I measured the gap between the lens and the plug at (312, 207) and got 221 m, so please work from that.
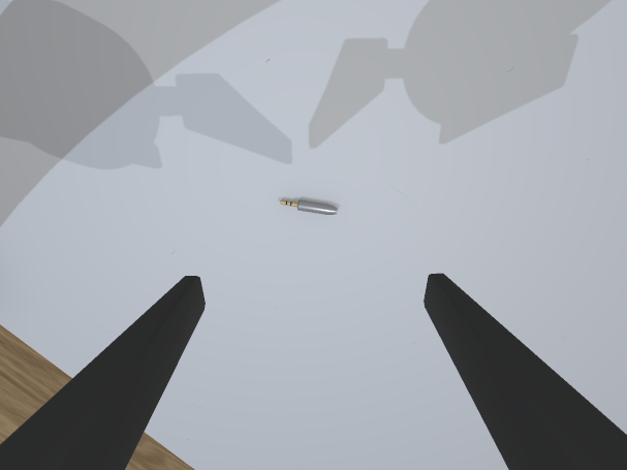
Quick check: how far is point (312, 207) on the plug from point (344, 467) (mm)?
376 mm
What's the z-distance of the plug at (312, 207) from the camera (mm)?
It looks closer to 221 mm, so I'd double-check that 221 m.
